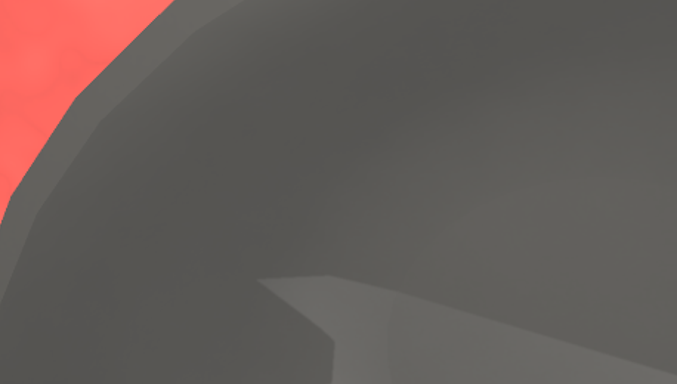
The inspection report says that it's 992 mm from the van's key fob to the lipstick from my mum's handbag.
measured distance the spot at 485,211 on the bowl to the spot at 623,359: 31 mm
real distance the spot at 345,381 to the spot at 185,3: 82 mm
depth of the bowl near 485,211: 113 mm
